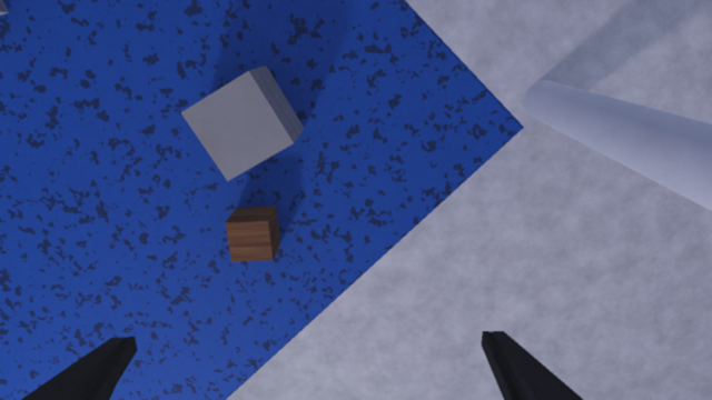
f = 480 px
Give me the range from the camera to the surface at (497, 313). 1313 millimetres
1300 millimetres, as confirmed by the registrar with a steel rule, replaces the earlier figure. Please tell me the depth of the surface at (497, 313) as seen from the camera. 1300 millimetres
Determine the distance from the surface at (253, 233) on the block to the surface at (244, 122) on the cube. 99 millimetres
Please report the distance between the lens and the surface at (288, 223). 435 millimetres
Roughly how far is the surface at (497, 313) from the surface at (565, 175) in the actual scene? 411 millimetres
